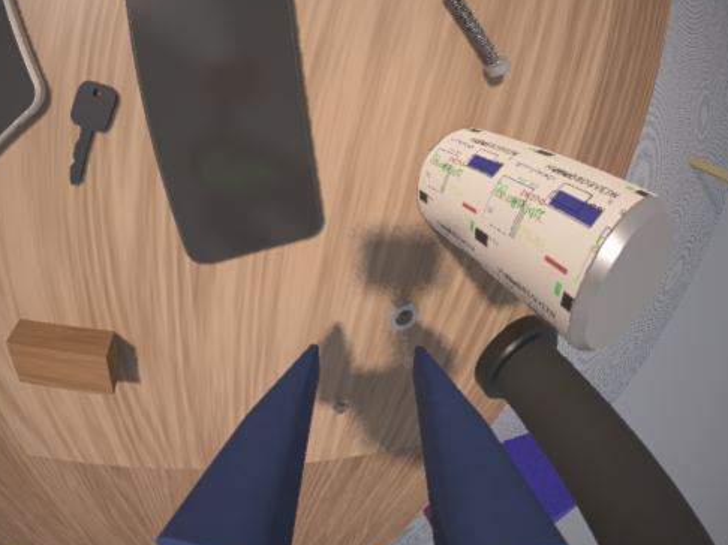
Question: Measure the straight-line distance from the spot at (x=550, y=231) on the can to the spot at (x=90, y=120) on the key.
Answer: Around 19.3cm.

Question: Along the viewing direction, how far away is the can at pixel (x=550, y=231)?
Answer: Around 10.8cm.

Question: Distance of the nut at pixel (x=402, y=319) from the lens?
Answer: Around 23.5cm.

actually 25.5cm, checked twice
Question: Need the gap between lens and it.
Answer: 25.5cm.

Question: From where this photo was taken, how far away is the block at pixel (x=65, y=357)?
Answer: Around 15.6cm.

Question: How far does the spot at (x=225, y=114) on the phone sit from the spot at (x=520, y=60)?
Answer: Around 18.3cm.

